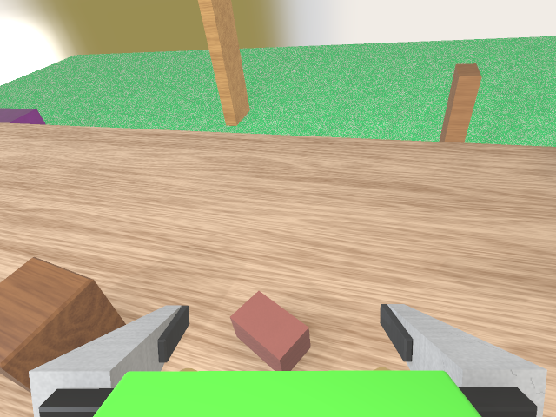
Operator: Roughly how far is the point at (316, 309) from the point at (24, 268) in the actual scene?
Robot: 0.168 metres
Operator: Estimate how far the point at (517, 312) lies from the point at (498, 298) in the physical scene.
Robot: 0.011 metres
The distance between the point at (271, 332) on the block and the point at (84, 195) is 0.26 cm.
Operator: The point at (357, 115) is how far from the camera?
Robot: 2.51 metres
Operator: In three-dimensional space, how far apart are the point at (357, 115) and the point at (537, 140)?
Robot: 1.119 metres
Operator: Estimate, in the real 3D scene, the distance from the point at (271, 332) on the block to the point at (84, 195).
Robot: Roughly 0.26 metres. The 0.26 cm figure must have the wrong number or unit.
